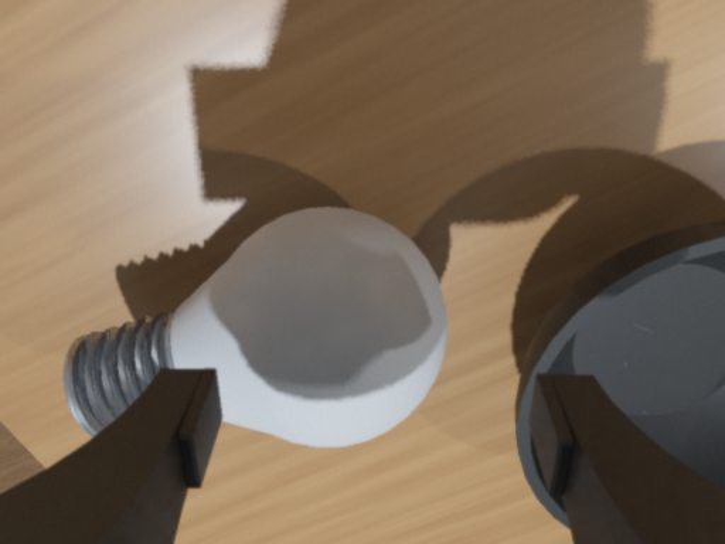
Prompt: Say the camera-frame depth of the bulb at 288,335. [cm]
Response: roughly 12.2 centimeters

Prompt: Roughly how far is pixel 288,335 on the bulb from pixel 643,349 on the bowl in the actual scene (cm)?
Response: roughly 10.6 centimeters

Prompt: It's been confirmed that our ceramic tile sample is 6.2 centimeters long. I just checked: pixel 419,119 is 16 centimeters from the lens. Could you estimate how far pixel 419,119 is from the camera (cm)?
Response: 16 centimeters

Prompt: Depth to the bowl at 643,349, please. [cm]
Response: roughly 18.6 centimeters

